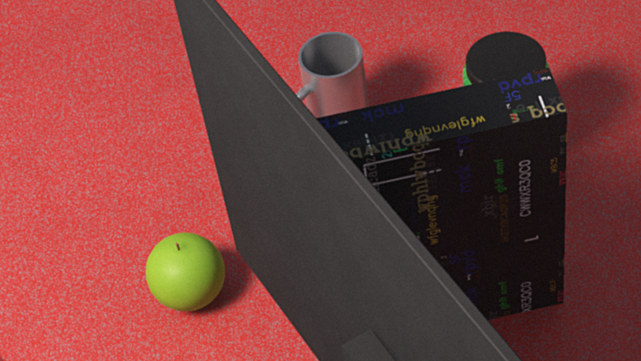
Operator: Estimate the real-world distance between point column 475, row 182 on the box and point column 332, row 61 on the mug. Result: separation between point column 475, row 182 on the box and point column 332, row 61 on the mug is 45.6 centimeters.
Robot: 45.6 centimeters
